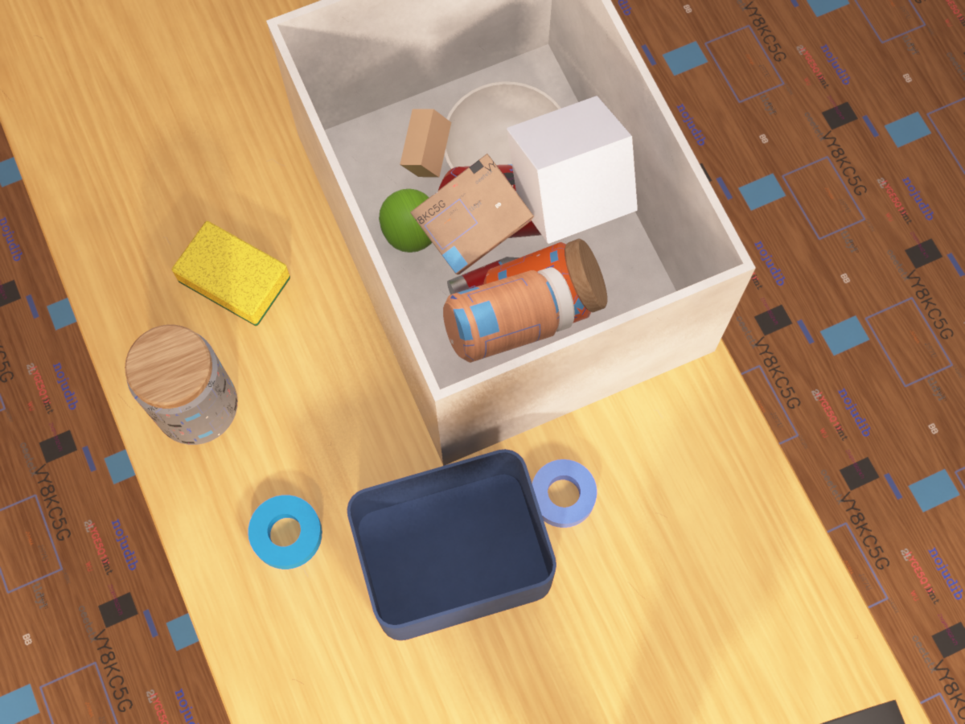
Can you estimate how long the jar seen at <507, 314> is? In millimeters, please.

It measures roughly 117 mm.

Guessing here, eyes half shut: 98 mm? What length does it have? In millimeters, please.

close to 117 mm

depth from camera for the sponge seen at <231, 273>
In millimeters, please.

Its depth is about 1361 mm.

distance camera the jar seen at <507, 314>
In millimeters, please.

The jar seen at <507, 314> sits about 1184 mm away.

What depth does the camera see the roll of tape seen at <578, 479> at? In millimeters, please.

About 1306 mm.

